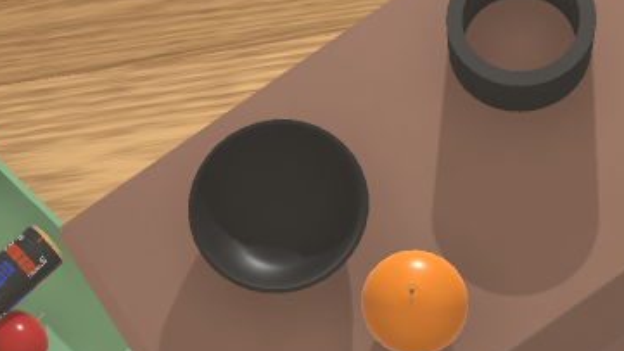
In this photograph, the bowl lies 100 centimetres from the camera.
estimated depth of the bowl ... 100 centimetres
